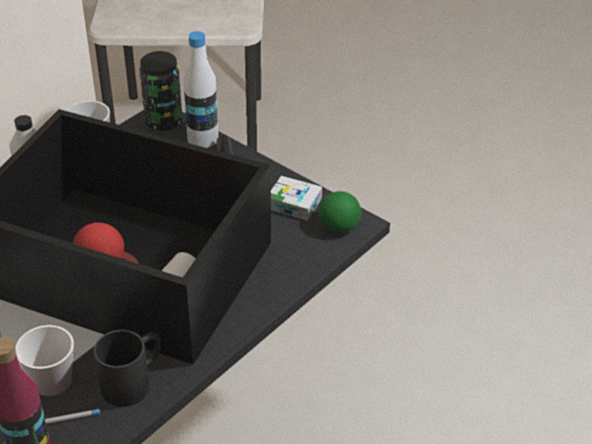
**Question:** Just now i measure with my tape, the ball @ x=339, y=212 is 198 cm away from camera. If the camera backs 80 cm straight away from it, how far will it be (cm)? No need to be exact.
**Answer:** 278

